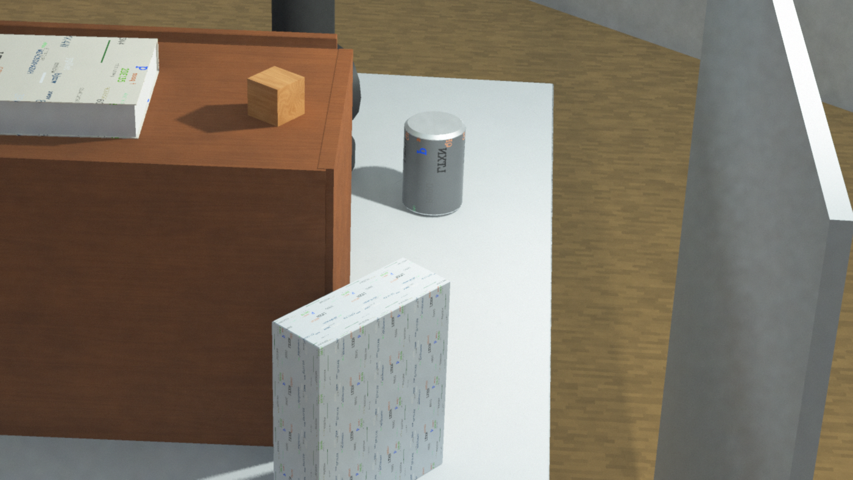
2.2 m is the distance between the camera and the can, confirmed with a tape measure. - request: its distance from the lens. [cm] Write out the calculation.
Distance = 220.0 cm (given)
Answer: 220.0 cm
